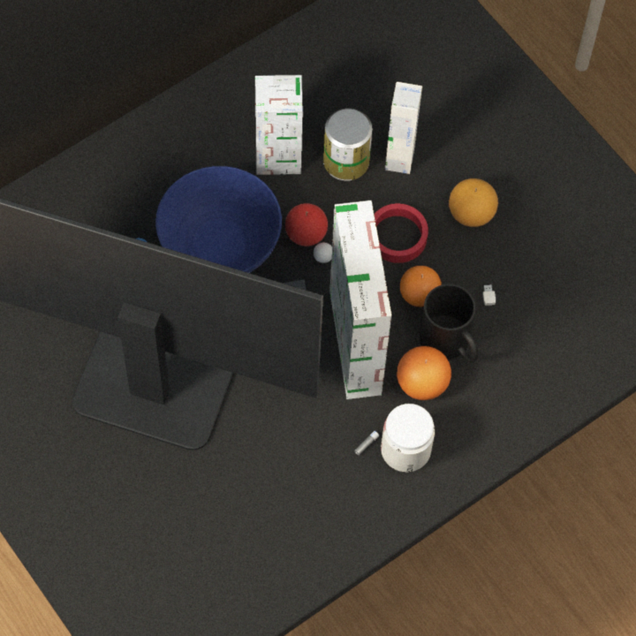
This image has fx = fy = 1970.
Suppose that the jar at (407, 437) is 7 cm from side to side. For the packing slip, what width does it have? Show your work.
Actual span = 7.0 cm (your figure)
Answer: 7.0 cm
